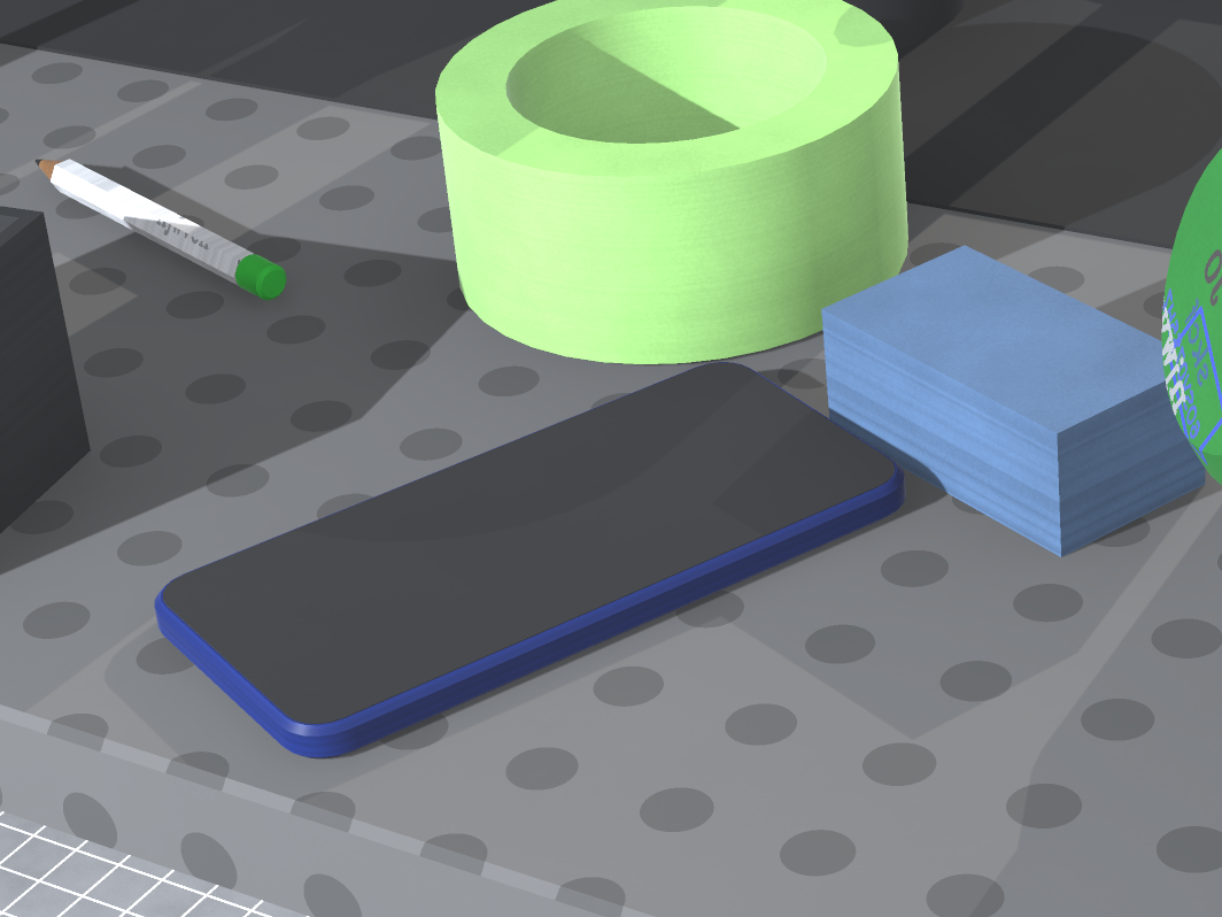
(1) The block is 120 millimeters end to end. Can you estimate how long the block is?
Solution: 120 millimeters
